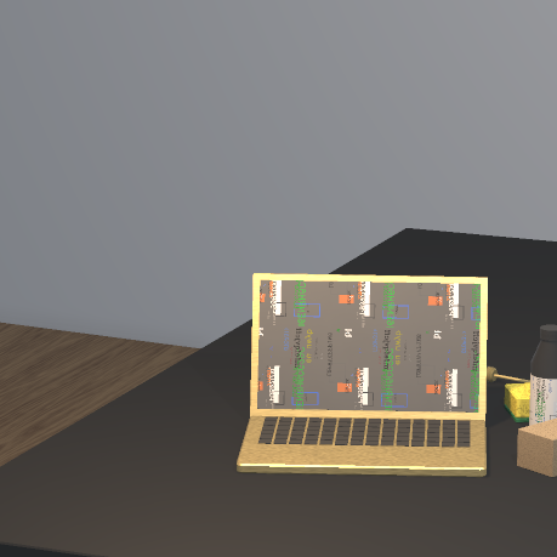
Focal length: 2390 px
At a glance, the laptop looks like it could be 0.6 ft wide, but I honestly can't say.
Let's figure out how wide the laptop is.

1 ft

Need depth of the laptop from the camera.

10.1 ft

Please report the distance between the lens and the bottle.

9.8 ft

